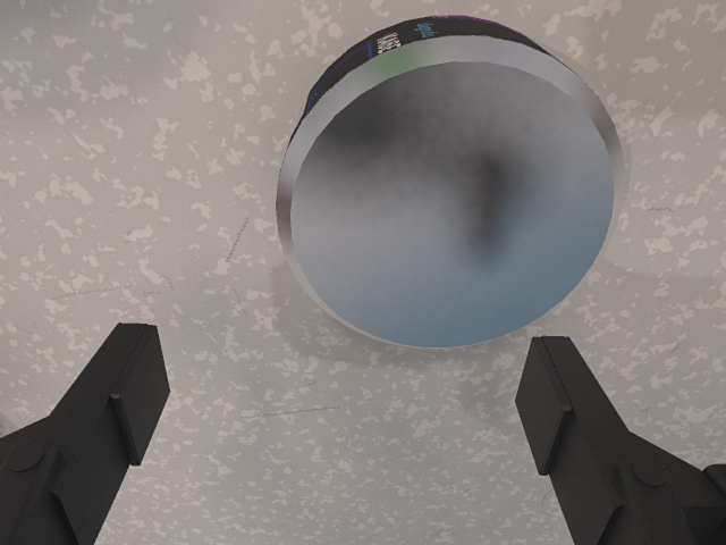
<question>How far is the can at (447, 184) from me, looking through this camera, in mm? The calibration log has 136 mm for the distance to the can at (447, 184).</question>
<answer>136 millimeters</answer>
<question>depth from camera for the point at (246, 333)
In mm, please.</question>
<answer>214 millimeters</answer>
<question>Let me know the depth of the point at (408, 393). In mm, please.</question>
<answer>233 millimeters</answer>
